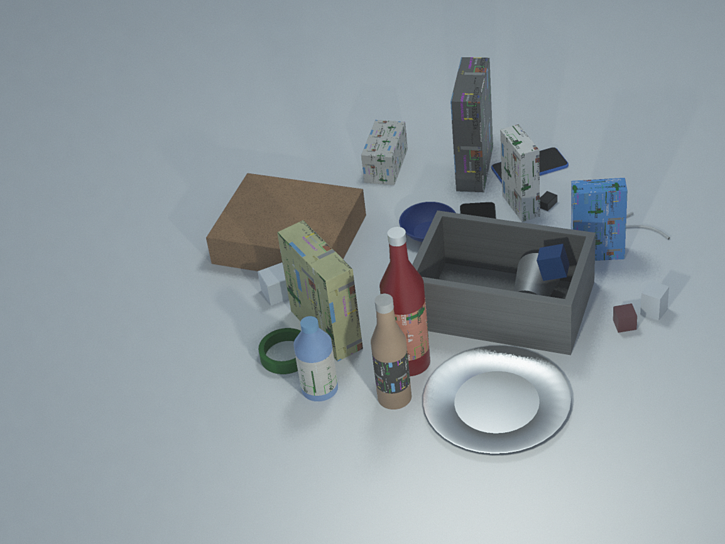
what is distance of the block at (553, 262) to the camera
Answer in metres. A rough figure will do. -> 2.5
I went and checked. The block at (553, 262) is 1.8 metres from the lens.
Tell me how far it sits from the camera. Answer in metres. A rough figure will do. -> 1.8
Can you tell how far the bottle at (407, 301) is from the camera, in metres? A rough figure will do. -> 1.7
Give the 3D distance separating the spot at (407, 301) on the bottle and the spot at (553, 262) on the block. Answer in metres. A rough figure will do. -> 0.2
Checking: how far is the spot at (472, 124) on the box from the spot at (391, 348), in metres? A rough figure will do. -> 0.4
